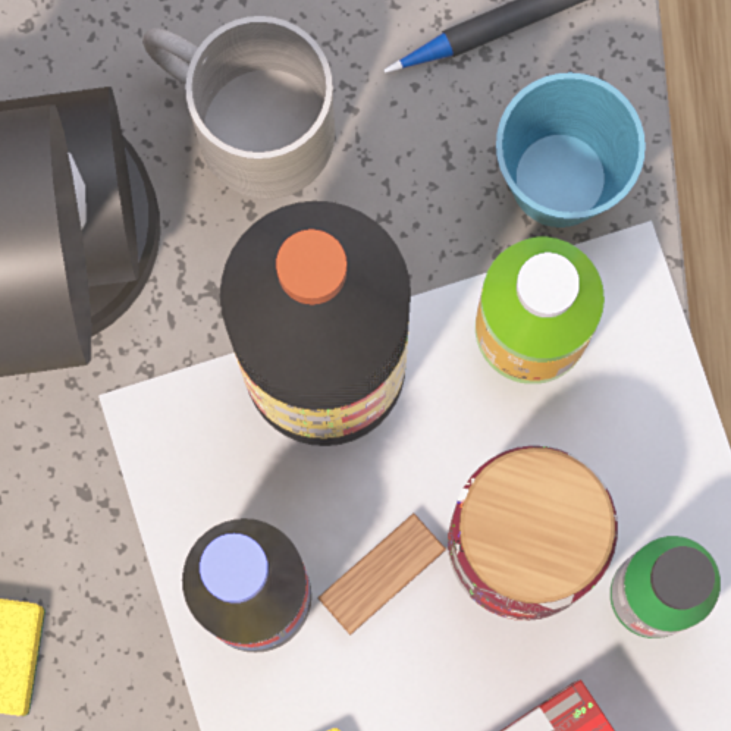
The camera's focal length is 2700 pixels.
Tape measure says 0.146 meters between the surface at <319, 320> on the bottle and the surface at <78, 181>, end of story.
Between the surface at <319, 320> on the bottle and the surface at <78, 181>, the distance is 0.146 meters.
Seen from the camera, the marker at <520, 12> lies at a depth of 1.136 meters.
